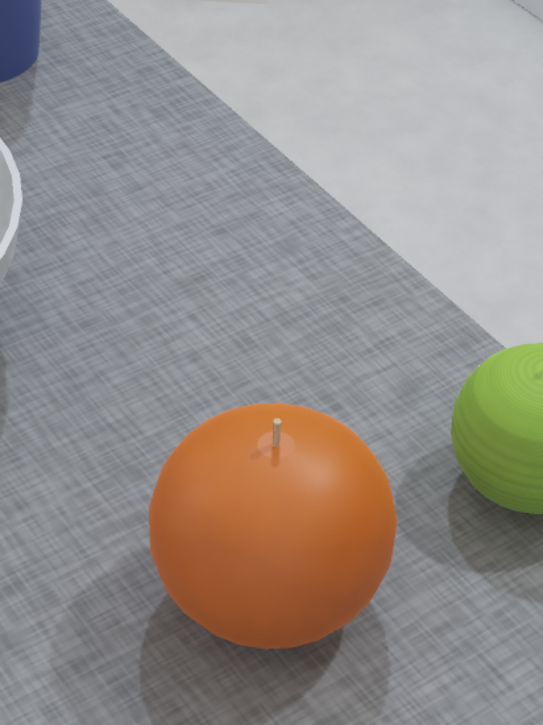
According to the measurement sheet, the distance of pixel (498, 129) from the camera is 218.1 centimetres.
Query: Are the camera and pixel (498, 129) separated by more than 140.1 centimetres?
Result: yep
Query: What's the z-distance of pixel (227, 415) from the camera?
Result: Pixel (227, 415) has a depth from the camera of 55.5 centimetres.
